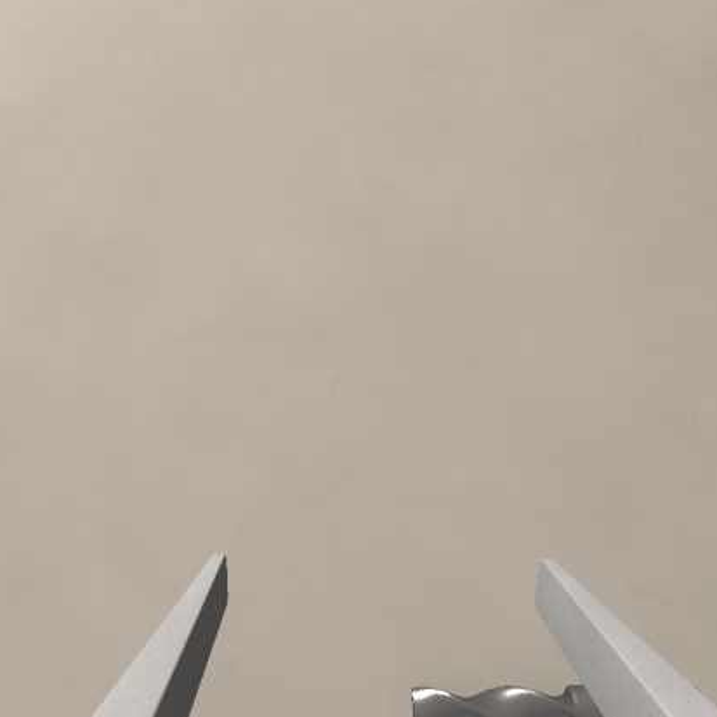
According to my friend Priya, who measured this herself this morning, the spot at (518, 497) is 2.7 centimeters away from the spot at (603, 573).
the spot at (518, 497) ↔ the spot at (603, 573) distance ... 2.7 centimeters.
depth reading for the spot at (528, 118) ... 17.6 centimeters.
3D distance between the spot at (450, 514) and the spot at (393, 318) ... 5.8 centimeters.
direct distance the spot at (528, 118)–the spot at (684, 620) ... 15.3 centimeters.
